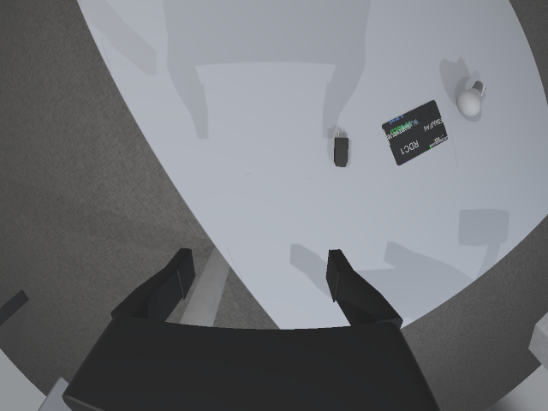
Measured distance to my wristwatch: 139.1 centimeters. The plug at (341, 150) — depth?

26.7 centimeters.

